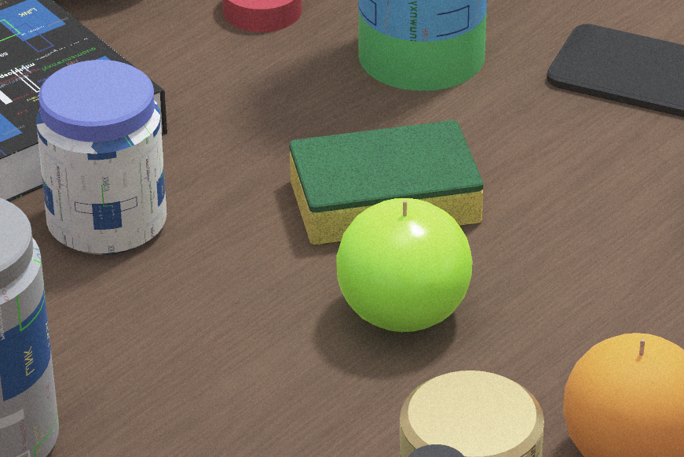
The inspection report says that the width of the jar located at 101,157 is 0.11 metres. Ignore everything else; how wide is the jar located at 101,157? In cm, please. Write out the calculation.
Actual size = 11.0 cm (as stated)
There's nothing to calculate: the width is 11.0 cm.
